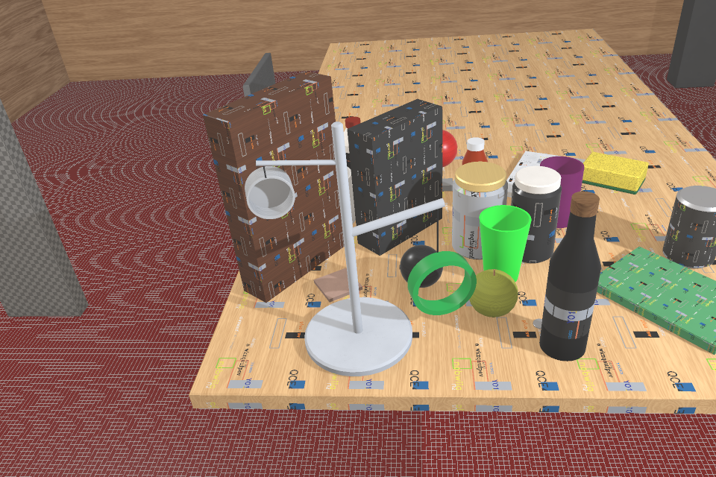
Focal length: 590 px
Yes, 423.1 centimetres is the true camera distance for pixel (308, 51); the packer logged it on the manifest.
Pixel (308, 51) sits 423.1 centimetres from the camera.
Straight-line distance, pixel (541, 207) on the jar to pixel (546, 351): 21.3 centimetres.
